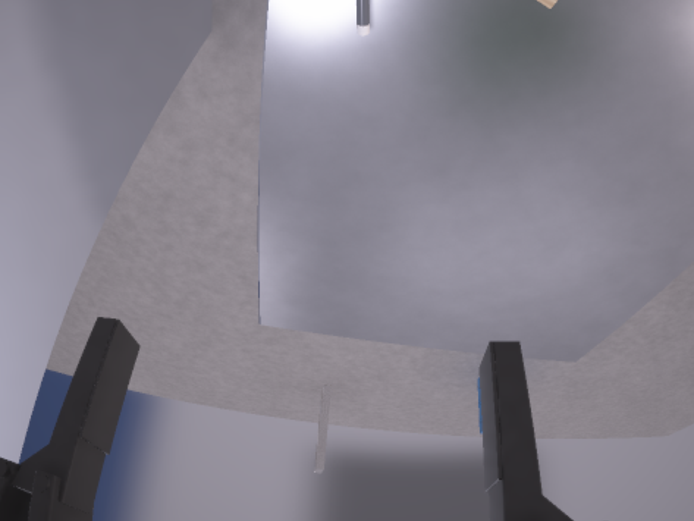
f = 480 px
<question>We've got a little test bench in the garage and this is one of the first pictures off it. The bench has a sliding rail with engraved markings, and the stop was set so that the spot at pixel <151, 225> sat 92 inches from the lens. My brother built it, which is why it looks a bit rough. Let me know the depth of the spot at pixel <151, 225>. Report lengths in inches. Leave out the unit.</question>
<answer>92</answer>
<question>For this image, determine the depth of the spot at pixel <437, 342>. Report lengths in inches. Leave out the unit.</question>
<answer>34.3</answer>
